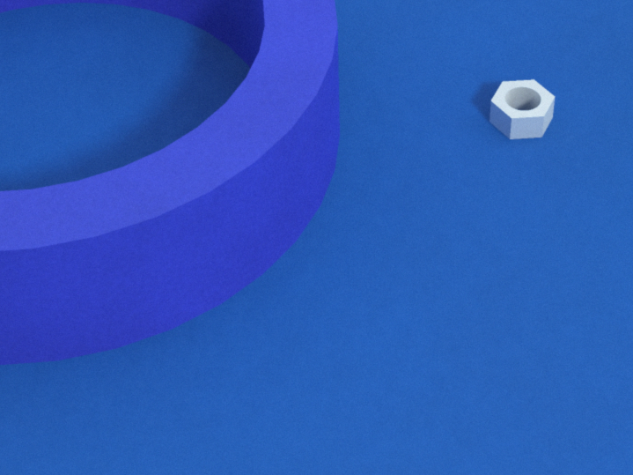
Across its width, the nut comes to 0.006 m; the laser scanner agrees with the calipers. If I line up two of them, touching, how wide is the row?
It works out to 0.012 m.
